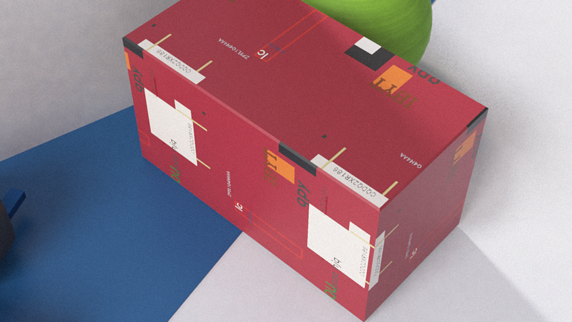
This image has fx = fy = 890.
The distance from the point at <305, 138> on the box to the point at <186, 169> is 83 millimetres.
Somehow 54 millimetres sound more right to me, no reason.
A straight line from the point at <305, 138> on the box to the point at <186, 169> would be 83 millimetres long.
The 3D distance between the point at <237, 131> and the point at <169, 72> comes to 36 millimetres.
